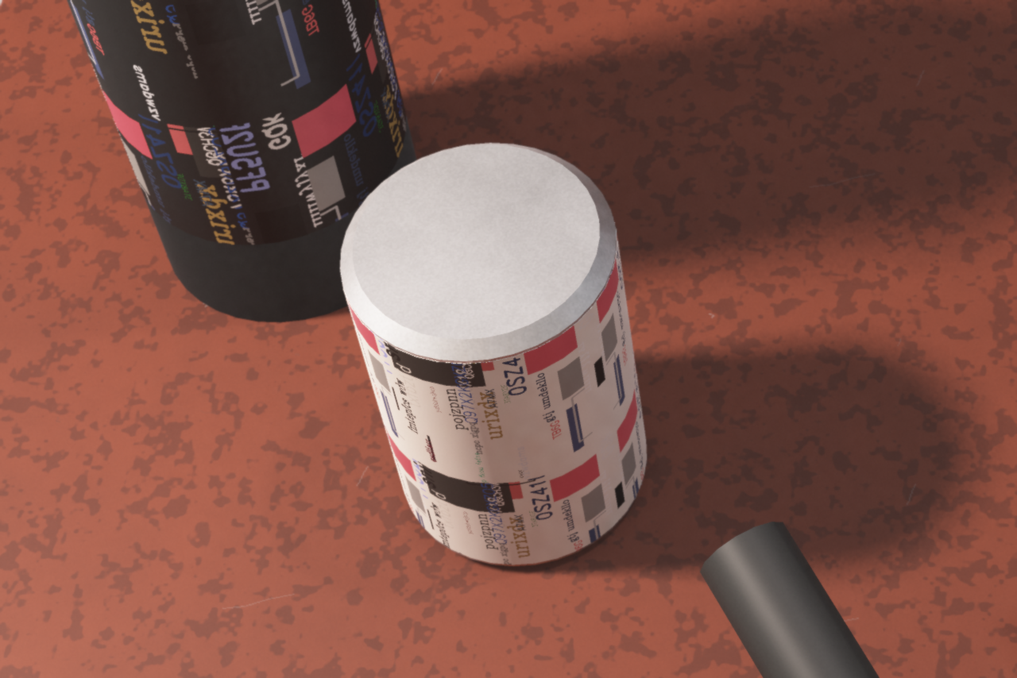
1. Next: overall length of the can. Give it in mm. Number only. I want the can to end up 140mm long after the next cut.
126
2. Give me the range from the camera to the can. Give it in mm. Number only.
591
